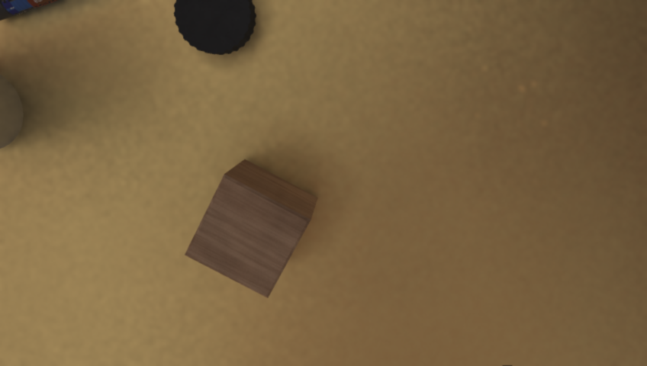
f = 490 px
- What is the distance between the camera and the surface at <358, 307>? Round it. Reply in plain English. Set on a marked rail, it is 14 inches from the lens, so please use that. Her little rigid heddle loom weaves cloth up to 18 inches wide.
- The camera is 14 inches from the surface at <358, 307>.
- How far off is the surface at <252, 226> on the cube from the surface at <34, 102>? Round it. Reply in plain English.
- It comes to 7 inches.
